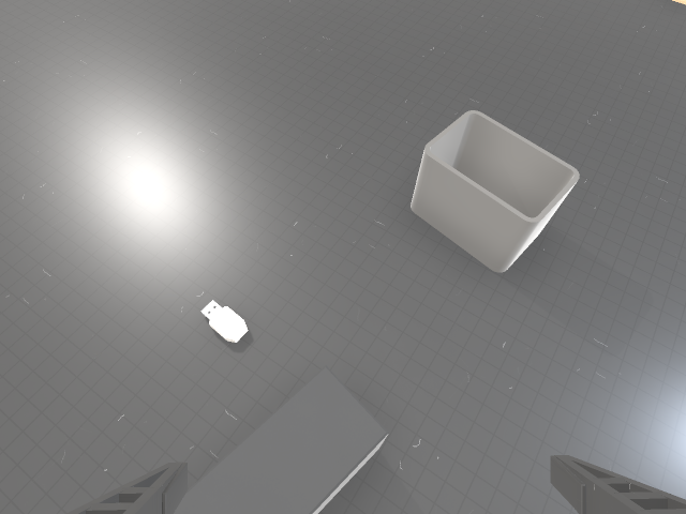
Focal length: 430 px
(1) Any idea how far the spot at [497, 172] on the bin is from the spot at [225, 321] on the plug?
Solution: Looks like 253 millimetres.
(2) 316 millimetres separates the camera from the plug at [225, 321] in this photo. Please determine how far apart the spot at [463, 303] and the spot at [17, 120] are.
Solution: It comes to 461 millimetres.
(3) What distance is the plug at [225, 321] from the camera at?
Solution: From what you told me, 316 millimetres.
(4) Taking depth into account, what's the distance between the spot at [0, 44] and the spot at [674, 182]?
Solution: I get 725 millimetres.
